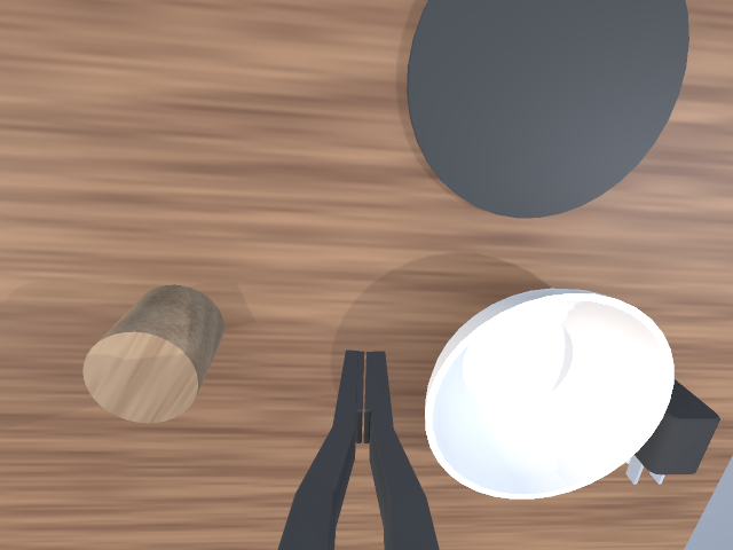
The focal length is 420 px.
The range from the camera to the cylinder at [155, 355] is 14.5 cm.
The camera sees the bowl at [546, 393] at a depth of 20.9 cm.
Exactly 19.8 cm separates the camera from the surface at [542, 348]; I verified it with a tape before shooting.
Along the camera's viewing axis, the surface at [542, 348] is 19.8 cm out.
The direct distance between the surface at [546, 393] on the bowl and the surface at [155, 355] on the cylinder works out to 17.6 cm.
